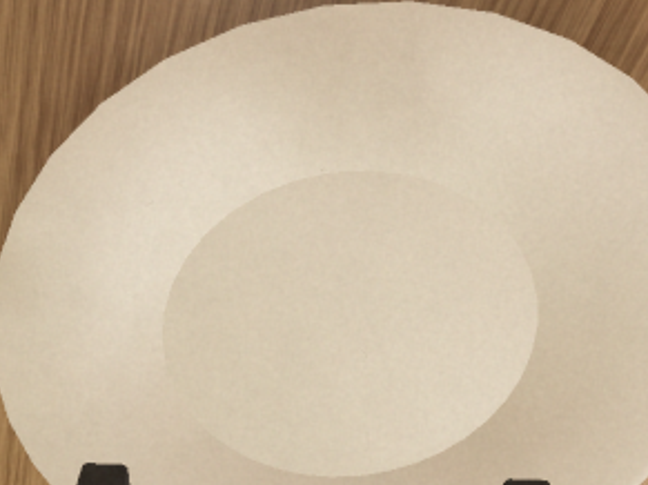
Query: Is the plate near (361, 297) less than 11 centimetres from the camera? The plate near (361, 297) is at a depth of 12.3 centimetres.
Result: No
